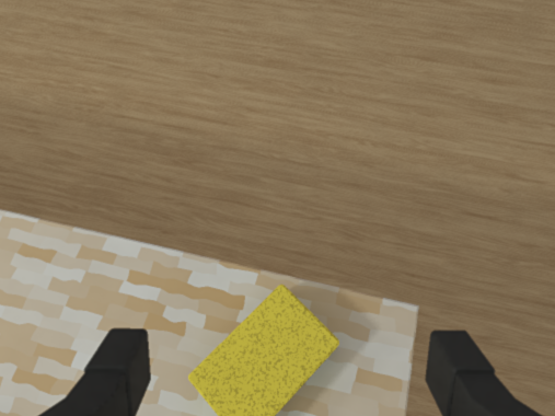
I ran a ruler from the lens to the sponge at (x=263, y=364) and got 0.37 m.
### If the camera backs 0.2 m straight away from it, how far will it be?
It works out to 0.57 m.

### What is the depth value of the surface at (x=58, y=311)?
0.43 m from the camera.

